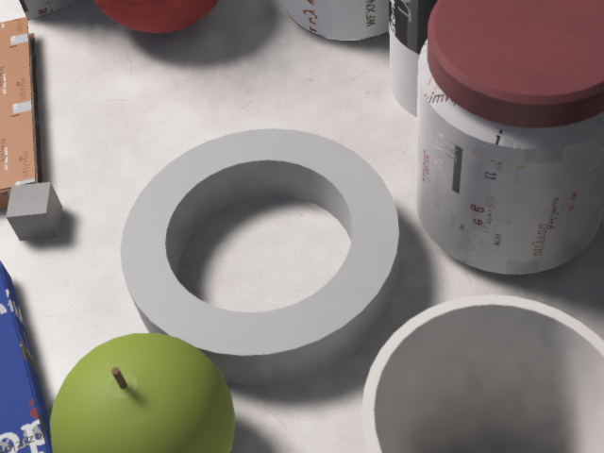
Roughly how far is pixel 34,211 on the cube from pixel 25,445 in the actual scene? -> approx 107 millimeters
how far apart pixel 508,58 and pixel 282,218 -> Looks like 134 millimeters.
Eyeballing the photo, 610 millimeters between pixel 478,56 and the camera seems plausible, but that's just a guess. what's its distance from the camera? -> Looks like 299 millimeters.
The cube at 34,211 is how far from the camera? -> Approximately 386 millimeters.
